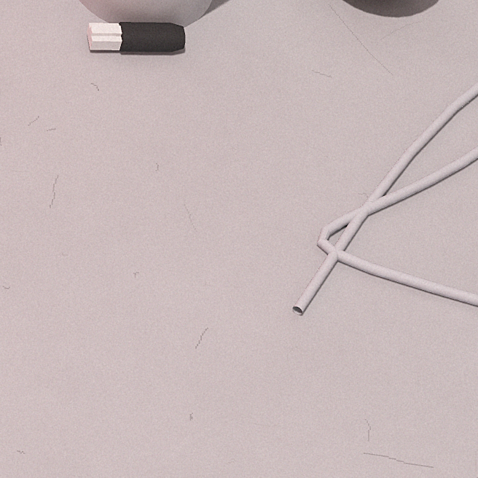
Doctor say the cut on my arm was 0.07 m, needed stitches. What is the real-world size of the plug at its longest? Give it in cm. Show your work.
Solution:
Distance from the camera ≈ 132.9 cm
Edge pixels: (87, 35), (185, 37)
Size in the image = √((185 − 87)² + (37 − 35)²) = 98 px
Focal length ≈ 2720 px
True size = distance from the camera × size in the image ÷ focal length = 132.9 × 98 ÷ 2720 = 4.8 cm
